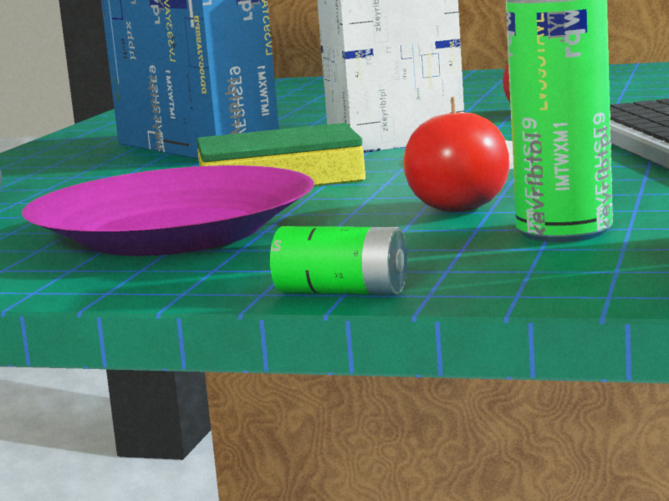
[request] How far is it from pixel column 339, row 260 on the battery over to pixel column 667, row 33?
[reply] 84.3 cm
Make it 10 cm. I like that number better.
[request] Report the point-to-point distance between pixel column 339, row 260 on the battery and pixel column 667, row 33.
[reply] 84.3 cm
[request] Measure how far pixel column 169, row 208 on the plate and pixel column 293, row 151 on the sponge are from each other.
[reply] 9.8 cm
